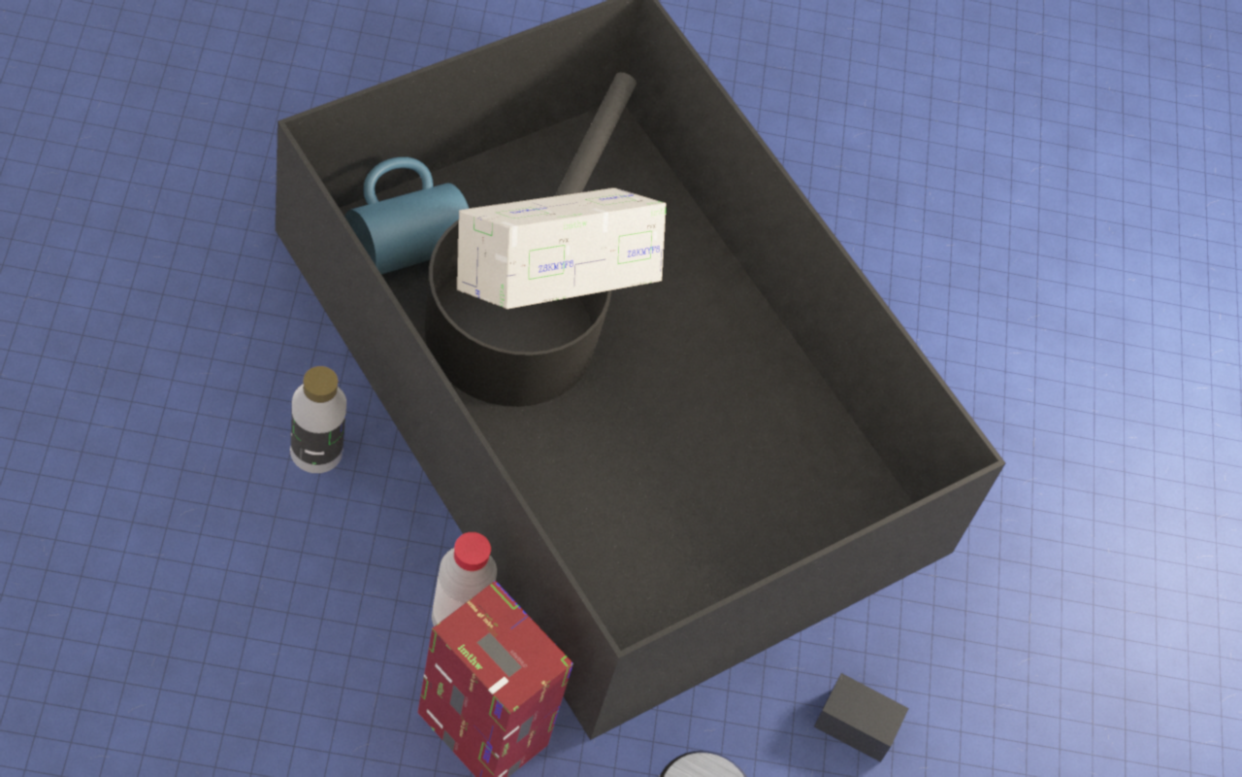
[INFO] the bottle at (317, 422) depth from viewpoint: 1.92 meters
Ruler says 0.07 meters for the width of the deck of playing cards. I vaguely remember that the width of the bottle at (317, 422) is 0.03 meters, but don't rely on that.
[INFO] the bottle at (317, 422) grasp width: 0.05 meters
